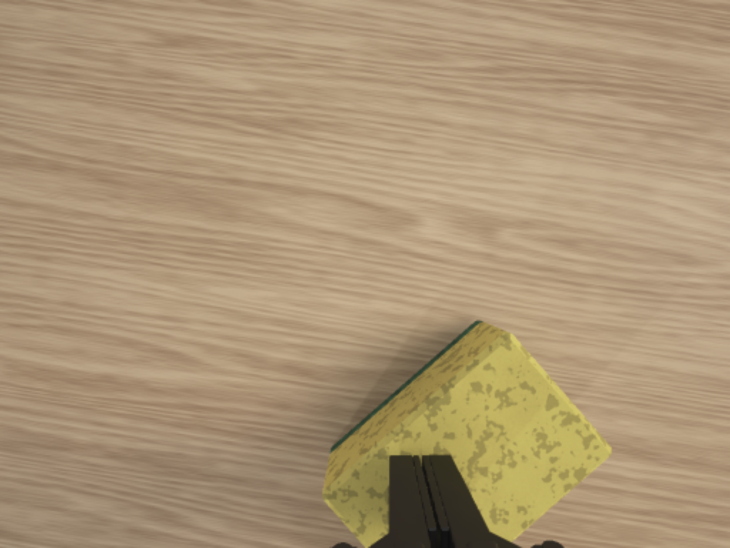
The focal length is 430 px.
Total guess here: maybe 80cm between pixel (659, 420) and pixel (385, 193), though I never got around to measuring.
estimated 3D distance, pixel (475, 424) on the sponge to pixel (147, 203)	16cm
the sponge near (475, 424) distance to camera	15cm
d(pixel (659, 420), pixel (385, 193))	15cm
